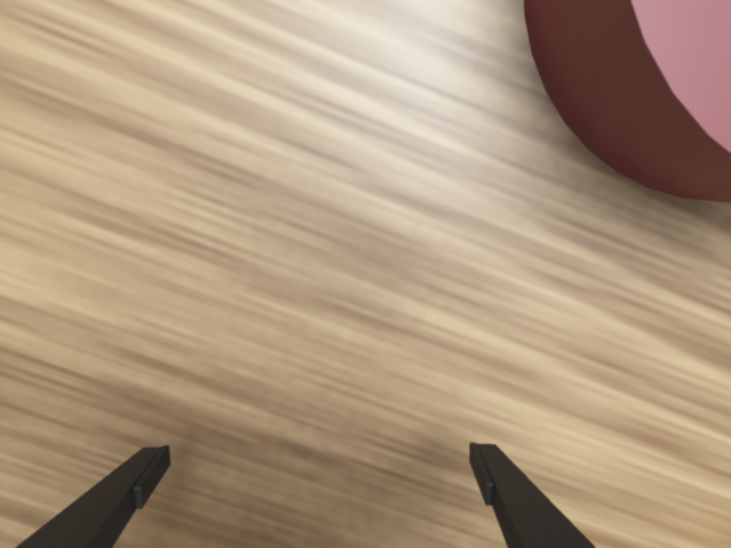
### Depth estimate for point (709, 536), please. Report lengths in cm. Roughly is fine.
16 cm

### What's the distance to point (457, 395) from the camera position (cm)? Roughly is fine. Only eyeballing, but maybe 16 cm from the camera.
15 cm

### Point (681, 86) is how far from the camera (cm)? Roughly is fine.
9 cm

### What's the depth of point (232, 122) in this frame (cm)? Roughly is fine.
14 cm

